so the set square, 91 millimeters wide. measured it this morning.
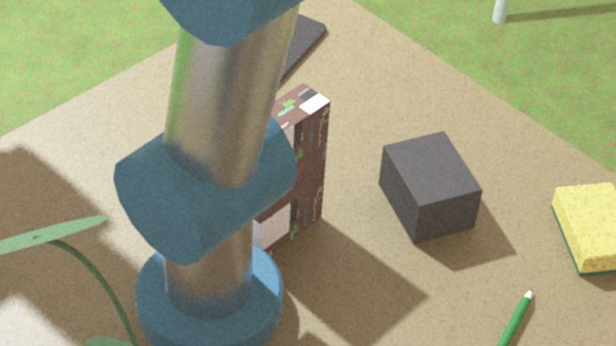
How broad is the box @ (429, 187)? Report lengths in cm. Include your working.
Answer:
Distance ≈ 122.8 cm
Endpoints: (392, 207), (465, 165)
Apparent span = sqrt((465 - 392)^2 + (207 - 165)^2) = 84 px
Focal length ≈ 1160 px
Actual span = distance * apparent span / focal length = 122.8 * 84 / 1160 = 8.9 cm
